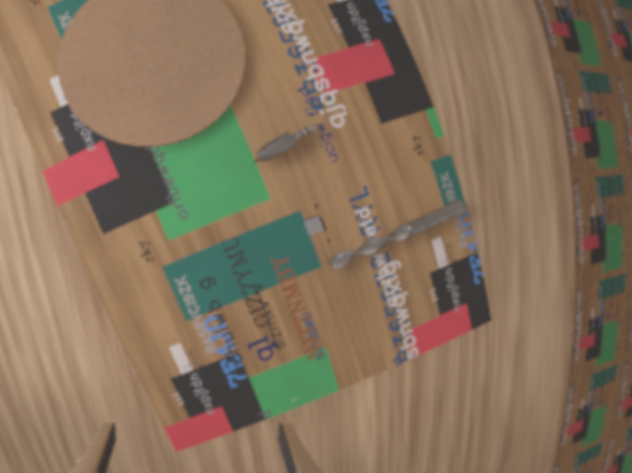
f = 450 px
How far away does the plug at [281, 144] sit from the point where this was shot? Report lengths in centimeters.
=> approx. 23 cm
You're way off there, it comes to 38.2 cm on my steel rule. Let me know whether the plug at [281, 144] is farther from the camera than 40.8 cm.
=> no
